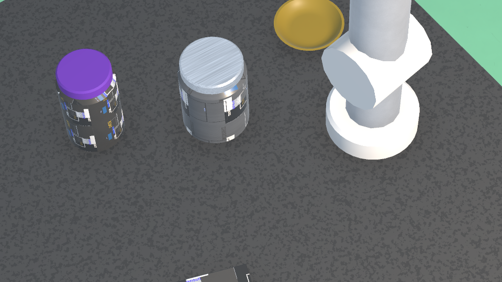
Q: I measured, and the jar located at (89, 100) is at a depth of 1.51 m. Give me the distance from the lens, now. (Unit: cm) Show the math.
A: Distance from the camera ≈ 151.0 cm (from the question)
Answer: 151.0 cm
